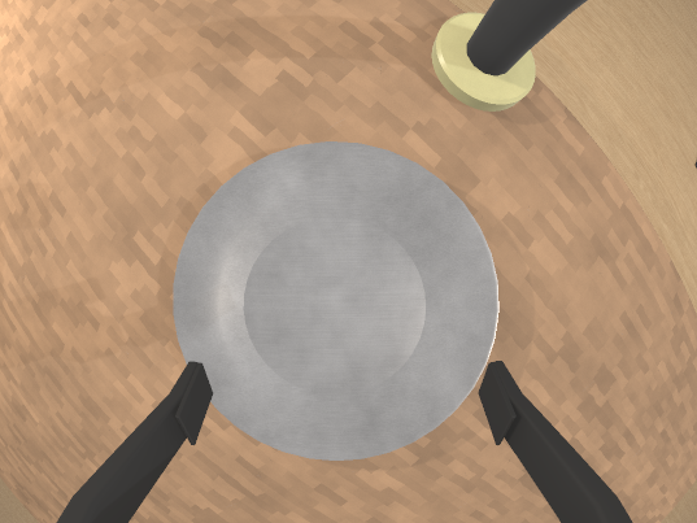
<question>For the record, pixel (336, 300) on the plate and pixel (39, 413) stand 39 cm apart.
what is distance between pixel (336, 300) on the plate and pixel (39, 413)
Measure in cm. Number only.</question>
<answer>39</answer>
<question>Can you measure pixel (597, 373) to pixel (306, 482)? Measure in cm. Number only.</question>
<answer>28.6</answer>
